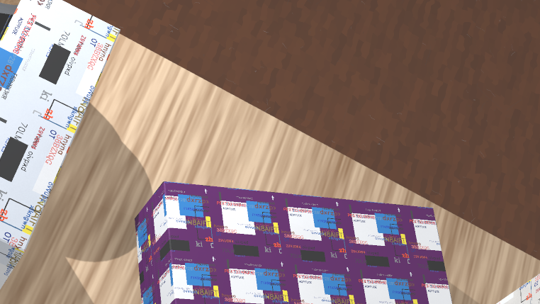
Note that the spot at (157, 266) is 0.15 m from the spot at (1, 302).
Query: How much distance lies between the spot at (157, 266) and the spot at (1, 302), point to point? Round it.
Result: 0.15 m
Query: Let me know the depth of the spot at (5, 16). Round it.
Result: 1.24 m
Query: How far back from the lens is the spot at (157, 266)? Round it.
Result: 1.27 m
